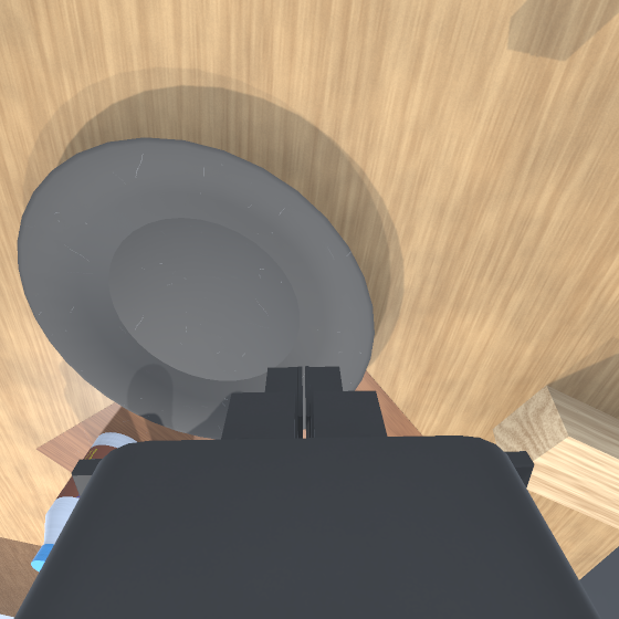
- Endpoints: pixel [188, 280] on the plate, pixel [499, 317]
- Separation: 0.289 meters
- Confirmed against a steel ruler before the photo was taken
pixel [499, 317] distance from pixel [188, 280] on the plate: 0.289 meters.
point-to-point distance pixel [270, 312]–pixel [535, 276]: 0.236 meters.
